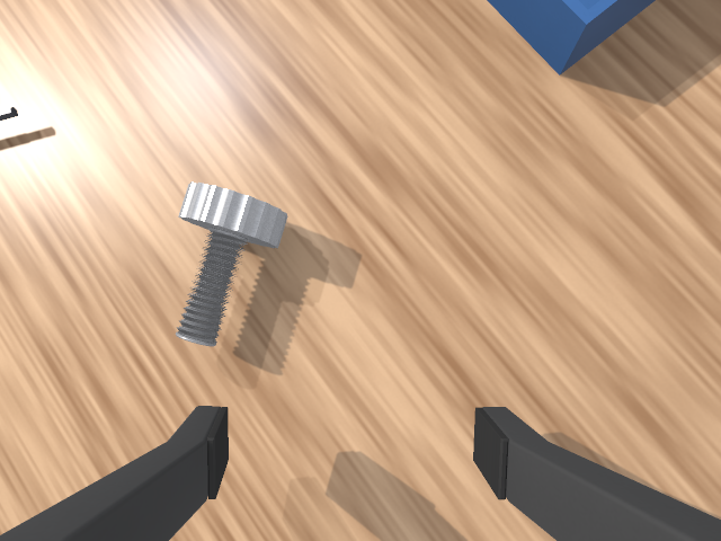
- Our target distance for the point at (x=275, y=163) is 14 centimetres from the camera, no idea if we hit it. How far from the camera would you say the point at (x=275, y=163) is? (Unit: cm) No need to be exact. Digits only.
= 16
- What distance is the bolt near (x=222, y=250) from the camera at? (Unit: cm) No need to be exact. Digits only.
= 14
